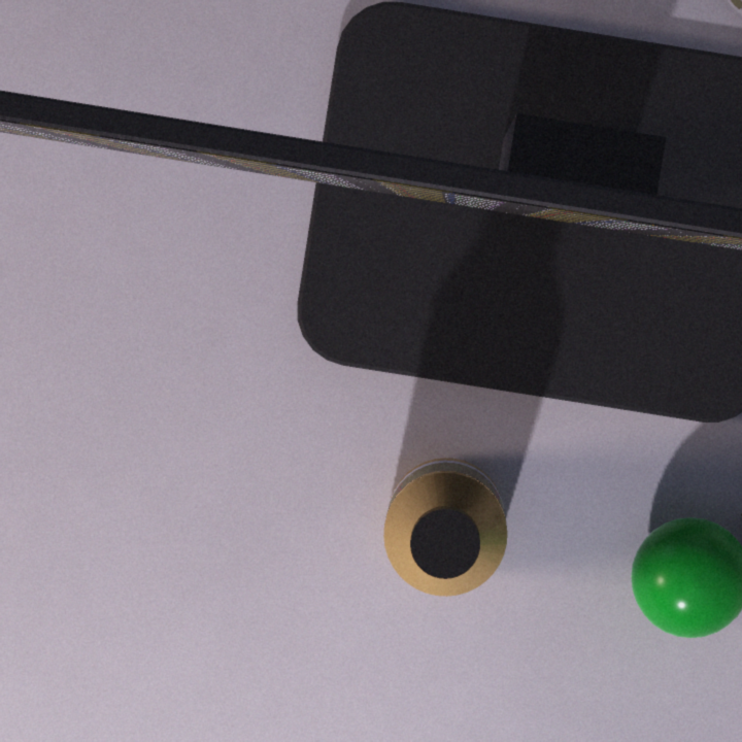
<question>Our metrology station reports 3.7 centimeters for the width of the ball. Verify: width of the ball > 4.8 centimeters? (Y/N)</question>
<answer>N</answer>
